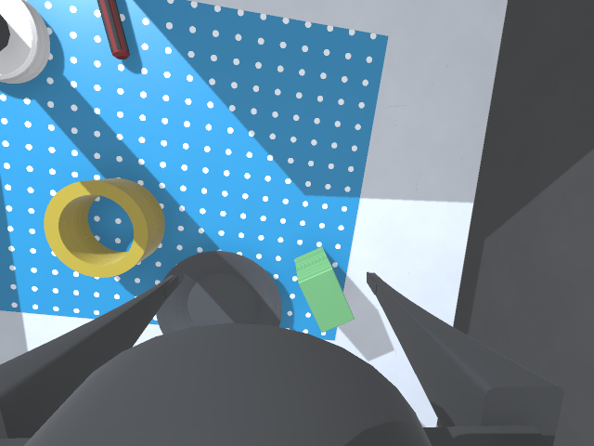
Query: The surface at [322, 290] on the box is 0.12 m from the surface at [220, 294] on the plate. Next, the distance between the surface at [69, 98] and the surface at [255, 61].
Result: Roughly 0.173 m
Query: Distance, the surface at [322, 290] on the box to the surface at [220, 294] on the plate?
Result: 0.12 m
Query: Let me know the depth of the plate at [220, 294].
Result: Roughly 0.31 m
